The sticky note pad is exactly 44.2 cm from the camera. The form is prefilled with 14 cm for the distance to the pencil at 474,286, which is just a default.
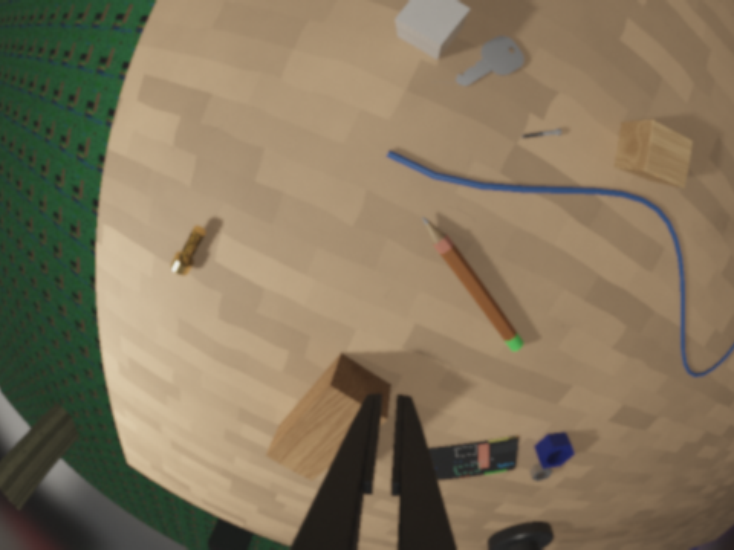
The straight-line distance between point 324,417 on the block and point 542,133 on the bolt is 22.1 cm.
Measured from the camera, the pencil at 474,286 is 18.6 cm away.
